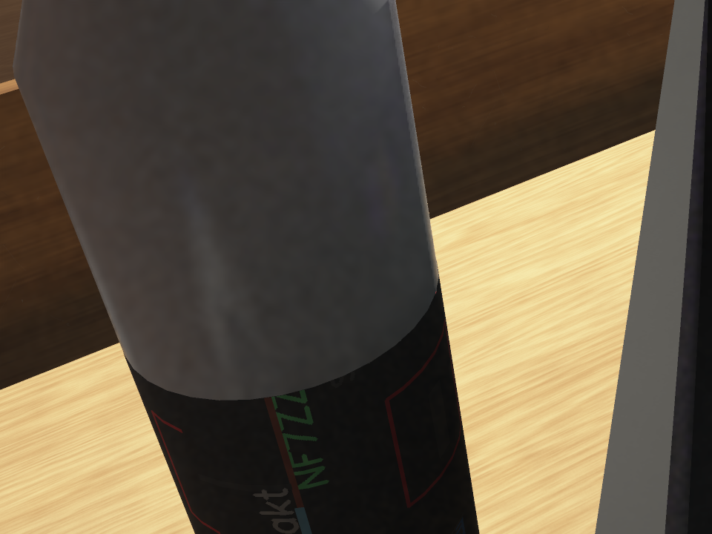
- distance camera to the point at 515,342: 466 millimeters.
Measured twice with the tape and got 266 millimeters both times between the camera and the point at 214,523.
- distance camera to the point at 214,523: 266 millimeters.
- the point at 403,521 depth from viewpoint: 264 millimeters.
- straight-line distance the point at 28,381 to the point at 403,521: 345 millimeters.
